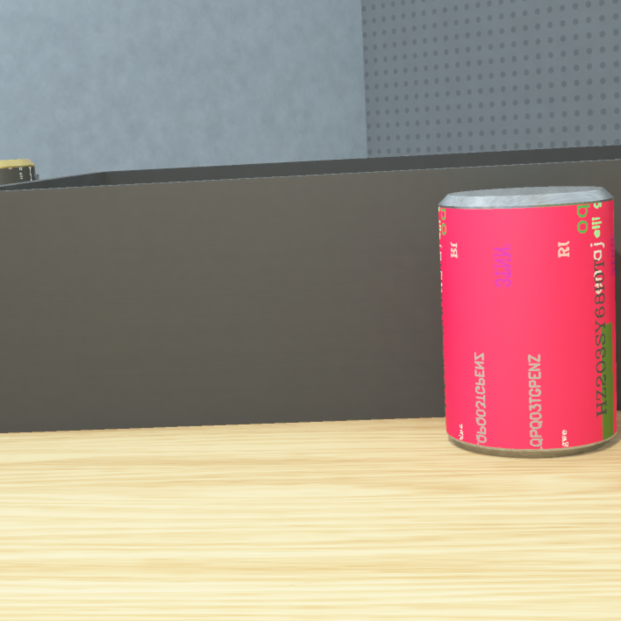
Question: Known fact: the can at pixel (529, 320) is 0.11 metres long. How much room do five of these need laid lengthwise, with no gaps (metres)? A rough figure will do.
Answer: 0.55 metres

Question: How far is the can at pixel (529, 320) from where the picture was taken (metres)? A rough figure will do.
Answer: ~0.49 metres

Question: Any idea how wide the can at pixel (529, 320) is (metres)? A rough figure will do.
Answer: ~0.07 metres

